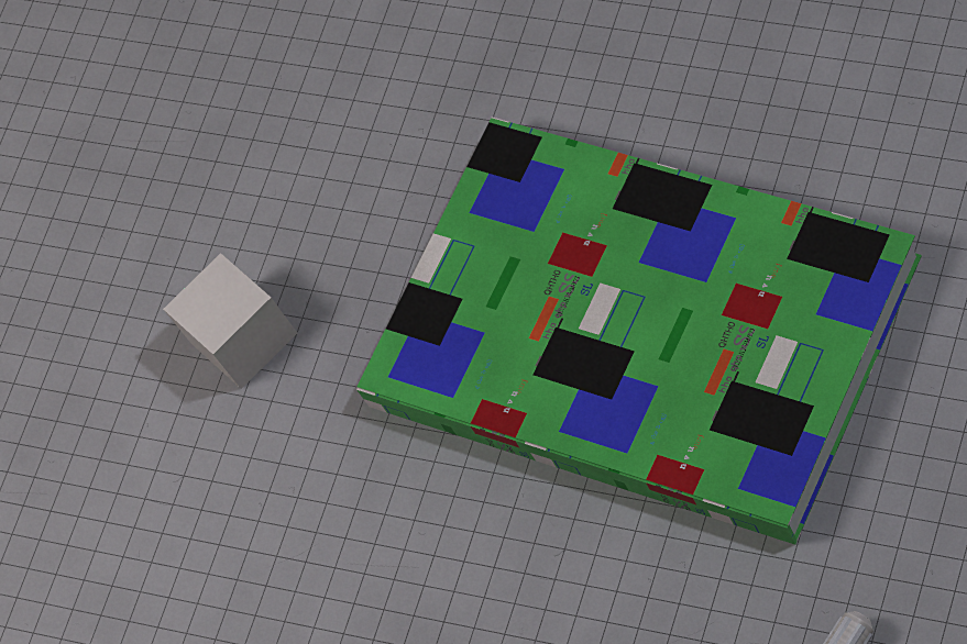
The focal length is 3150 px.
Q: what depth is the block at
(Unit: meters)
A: about 1.47m
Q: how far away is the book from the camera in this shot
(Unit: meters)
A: about 1.44m
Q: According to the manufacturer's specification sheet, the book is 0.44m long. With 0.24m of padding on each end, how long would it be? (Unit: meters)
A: 0.92m
